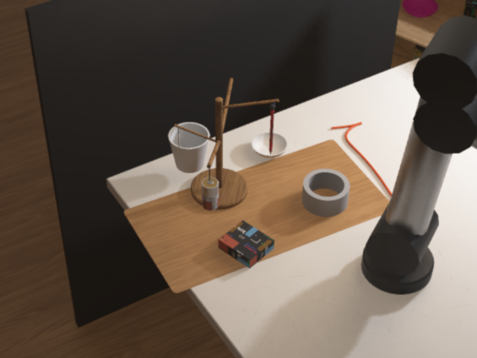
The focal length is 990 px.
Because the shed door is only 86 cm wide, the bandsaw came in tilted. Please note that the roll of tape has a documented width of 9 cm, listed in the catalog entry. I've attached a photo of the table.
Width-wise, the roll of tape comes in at 9 cm.
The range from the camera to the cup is 204 cm.
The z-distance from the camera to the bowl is 212 cm.
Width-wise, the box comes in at 9 cm.
